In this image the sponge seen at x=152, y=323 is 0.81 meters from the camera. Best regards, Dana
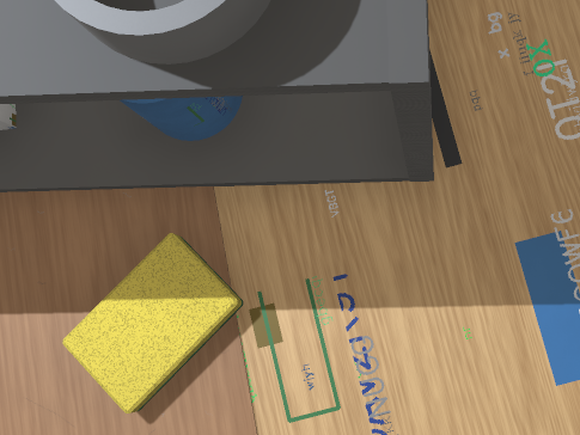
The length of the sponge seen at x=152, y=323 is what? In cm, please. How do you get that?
Depth ≈ 81.0 cm (from the question)
Opposite edges: (96, 379), (209, 266)
Size in pixels = √((209 - 96)² + (379 - 266)²) = 160 px
Focal length ≈ 1160 px
Physical size = depth × size in pixels / focal length = 81.0 × 160 / 1160 = 11.2 cm
